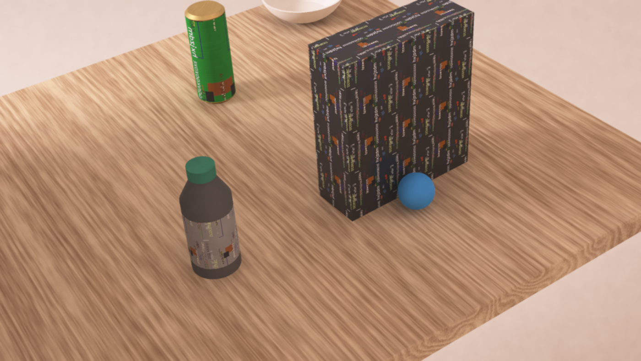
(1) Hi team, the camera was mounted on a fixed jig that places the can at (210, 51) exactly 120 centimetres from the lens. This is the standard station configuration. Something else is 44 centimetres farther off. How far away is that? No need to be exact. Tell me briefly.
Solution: It works out to 164 centimetres.
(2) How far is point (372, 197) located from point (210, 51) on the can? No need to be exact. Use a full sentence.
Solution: Going straight from point (210, 51) on the can to point (372, 197) covers 32 centimetres.
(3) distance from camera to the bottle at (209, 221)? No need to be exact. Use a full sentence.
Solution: Seen from the camera, the bottle at (209, 221) lies at a depth of 93 centimetres.
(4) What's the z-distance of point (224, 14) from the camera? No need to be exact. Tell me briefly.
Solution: The distance between the lens and point (224, 14) is 119 centimetres.
